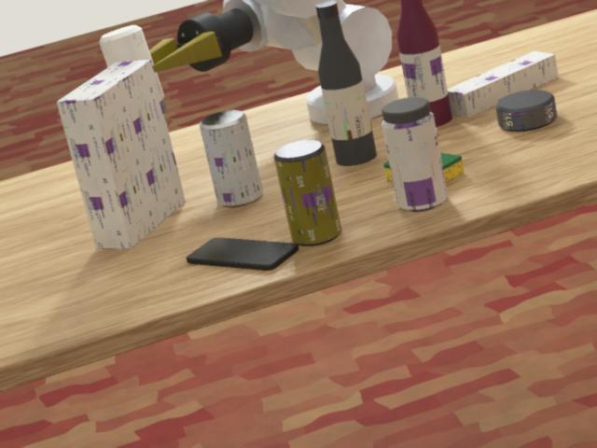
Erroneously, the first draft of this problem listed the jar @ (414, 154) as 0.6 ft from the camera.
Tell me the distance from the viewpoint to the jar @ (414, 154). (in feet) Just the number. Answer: 6.6
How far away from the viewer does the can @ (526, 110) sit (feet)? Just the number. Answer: 7.4
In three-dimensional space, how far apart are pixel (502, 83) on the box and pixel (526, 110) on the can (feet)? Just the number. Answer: 0.5
